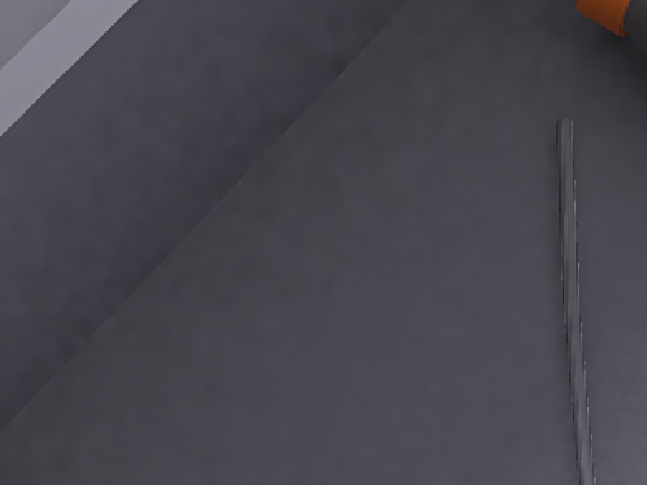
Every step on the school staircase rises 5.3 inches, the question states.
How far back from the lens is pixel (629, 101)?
Approximately 29 inches
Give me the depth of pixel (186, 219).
Approximately 27.6 inches
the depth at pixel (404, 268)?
Approximately 27.8 inches
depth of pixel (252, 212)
Approximately 28.1 inches
